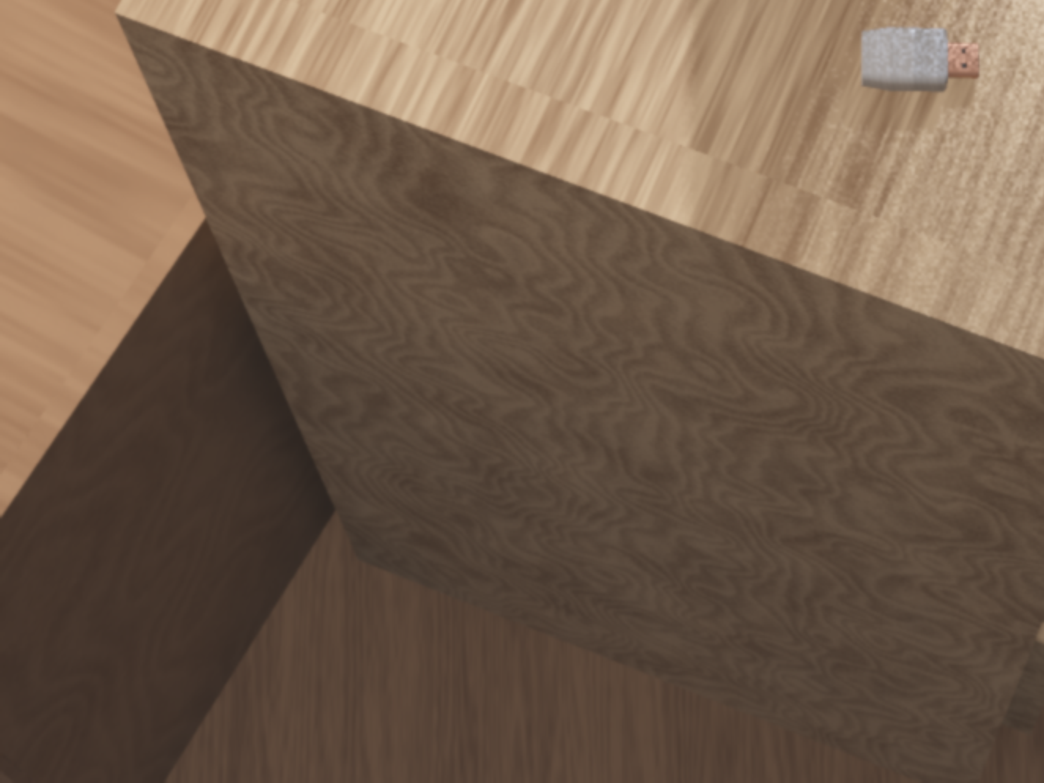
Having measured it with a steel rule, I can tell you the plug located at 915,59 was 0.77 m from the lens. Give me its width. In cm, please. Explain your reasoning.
Depth: about 77.0 cm (given)
Endpoints: (920, 29), (920, 90)
Size in pixels = 90 - 29 = 61 px
Focal length: about 2750 px
True size = depth * size in pixels / focal length = 77.0 * 61 / 2750 = 1.7 cm
